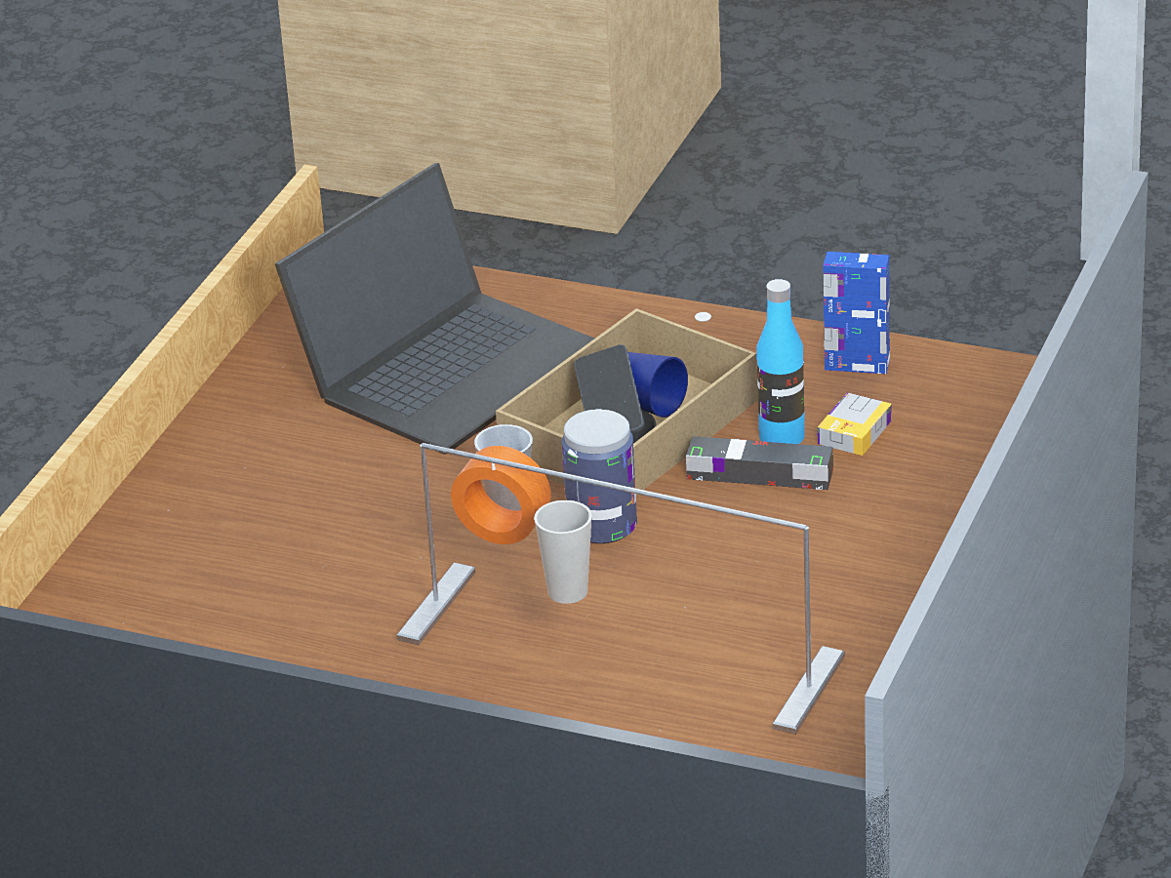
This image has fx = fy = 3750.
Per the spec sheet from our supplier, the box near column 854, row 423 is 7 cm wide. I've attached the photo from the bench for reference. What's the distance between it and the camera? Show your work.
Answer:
Actual span ≈ 7.0 cm (as stated)
Opposite edges: (826, 416), (881, 431)
Apparent span = √((881 − 826)² + (431 − 416)²) = 57 px
Distance = focal length × actual span / apparent span = 3750 × 7.0 / 57 = 460.5 cm
